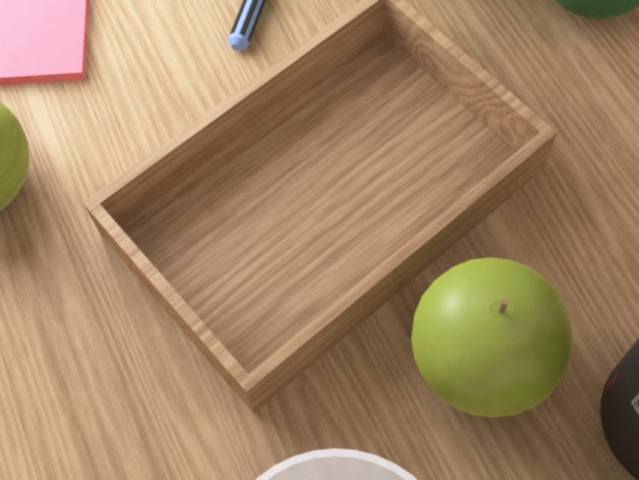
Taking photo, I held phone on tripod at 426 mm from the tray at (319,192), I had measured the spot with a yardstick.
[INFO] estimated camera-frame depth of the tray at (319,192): 426 mm.
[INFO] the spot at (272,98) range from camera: 432 mm.
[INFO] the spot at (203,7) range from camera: 475 mm.
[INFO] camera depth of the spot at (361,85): 449 mm.
